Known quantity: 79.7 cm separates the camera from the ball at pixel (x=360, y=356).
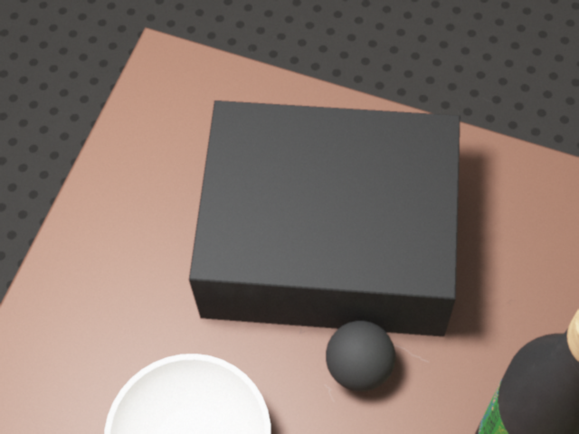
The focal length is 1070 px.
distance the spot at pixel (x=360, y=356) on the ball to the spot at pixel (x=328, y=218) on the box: 10.7 cm
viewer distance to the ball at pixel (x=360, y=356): 79.7 cm
